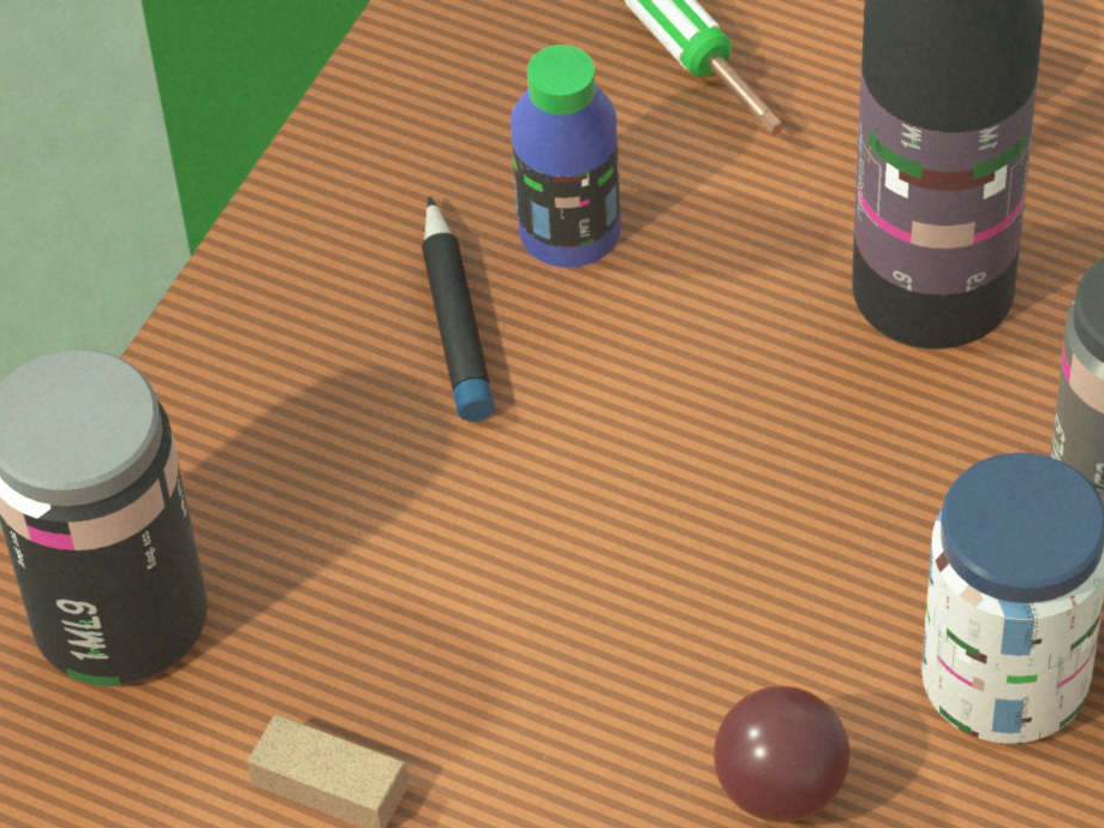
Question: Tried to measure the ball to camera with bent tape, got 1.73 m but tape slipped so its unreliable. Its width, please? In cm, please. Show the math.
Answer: Distance from the camera: about 148.7 cm
Edges: (721, 723), (842, 784)
Size in pixels = sqrt((842 - 721)^2 + (784 - 723)^2) = 136 px
Focal length: about 3610 px
Physical size = distance from the camera * size in pixels / focal length = 148.7 * 136 / 3610 = 5.6 cm
